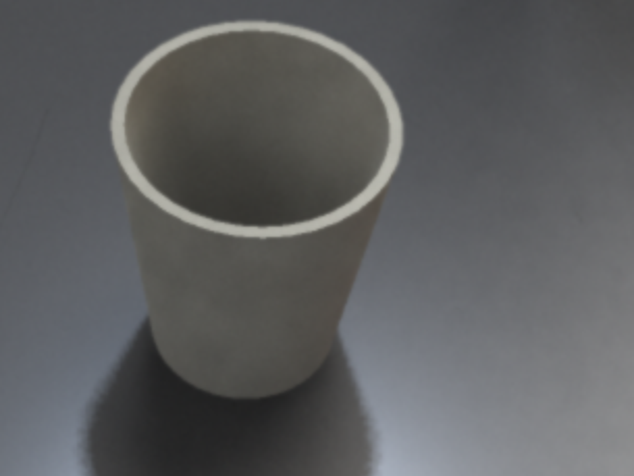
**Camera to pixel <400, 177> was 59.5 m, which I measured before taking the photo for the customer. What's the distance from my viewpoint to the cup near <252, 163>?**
roughly 54.7 cm

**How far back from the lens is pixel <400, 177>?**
It looks closer to 59.5 cm, so I'd double-check that 59.5 m.

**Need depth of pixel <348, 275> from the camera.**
roughly 51.4 cm

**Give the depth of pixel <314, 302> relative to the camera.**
roughly 51.1 cm

